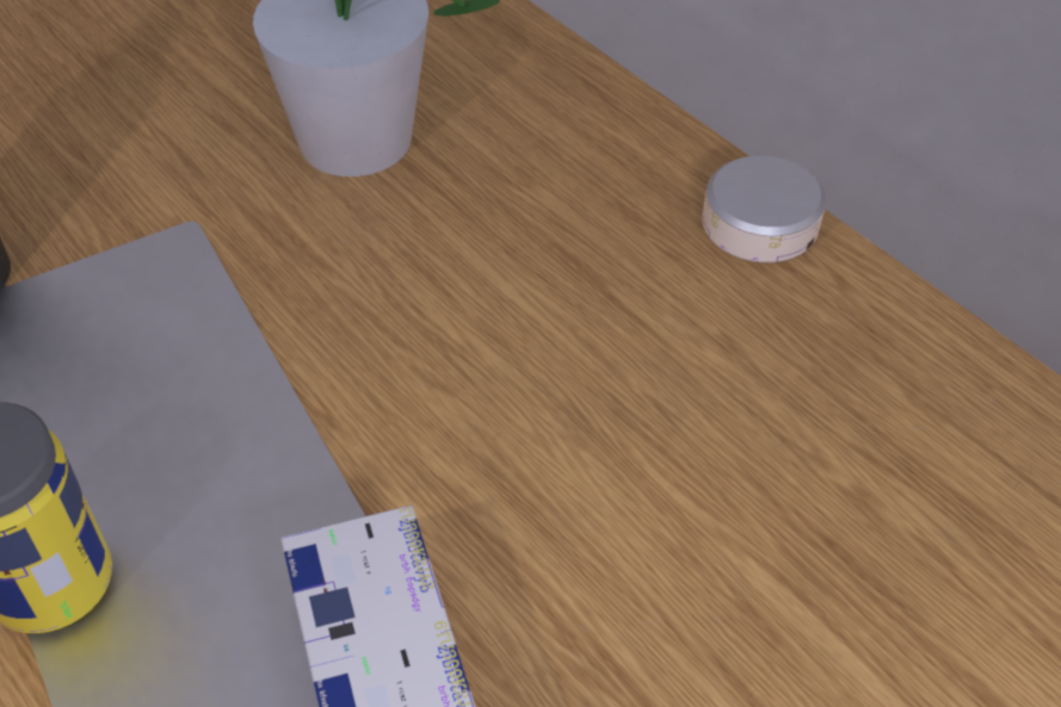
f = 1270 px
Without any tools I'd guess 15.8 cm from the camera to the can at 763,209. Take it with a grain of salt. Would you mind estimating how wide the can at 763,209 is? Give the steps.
Distance: about 90.9 cm
Opposite edges: (706, 197), (820, 220)
Apparent size = sqrt((820 - 706)^2 + (220 - 197)^2) = 116 px
Real size = distance * apparent size / focal length = 90.9 * 116 / 1270 = 8.3 cm
